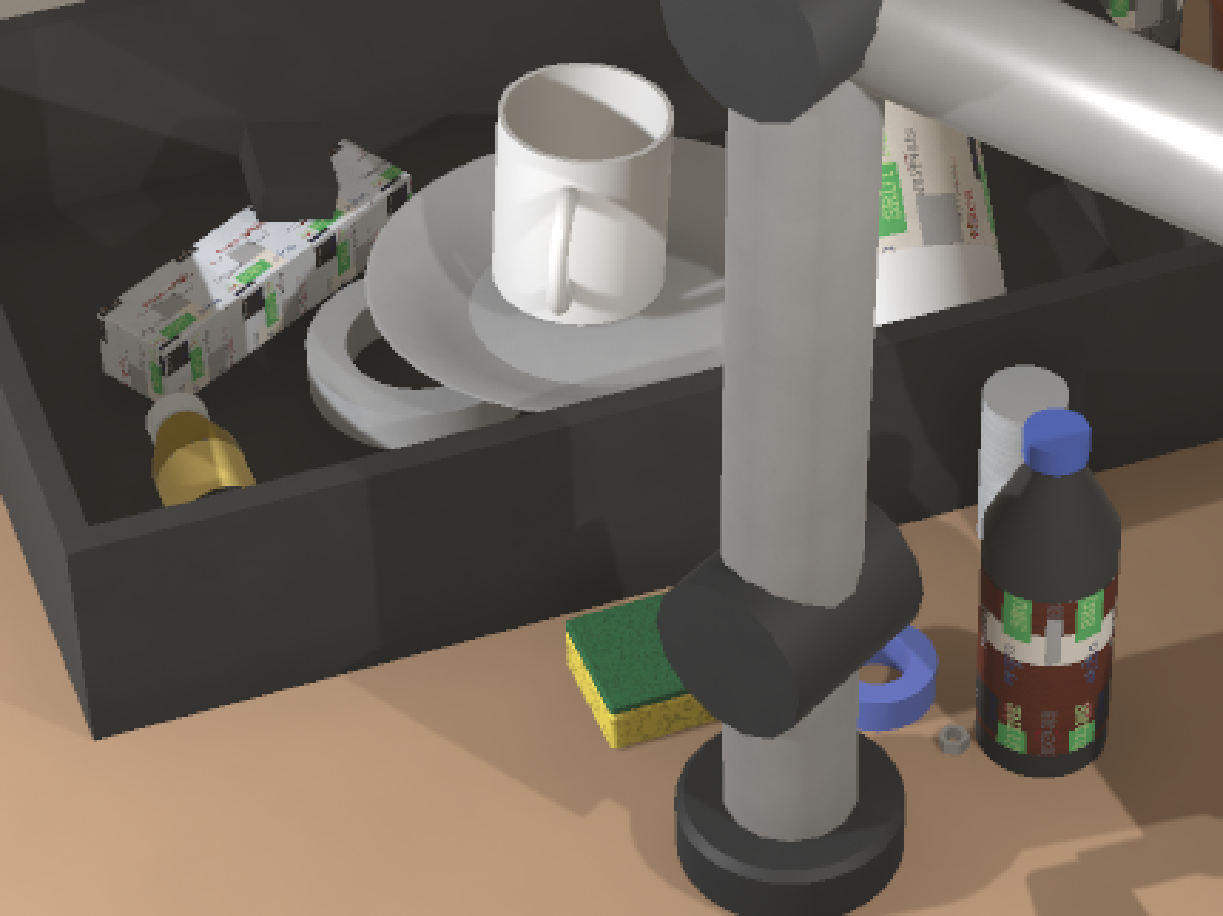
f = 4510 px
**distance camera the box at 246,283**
Roughly 2.28 meters.

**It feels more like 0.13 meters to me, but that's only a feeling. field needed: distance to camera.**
2.28 meters, roughly.

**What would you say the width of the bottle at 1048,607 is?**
I'd say 0.06 meters.

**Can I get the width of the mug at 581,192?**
I'd estimate 0.08 meters.

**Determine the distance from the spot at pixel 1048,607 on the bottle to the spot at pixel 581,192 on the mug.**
My estimate is 0.35 meters.

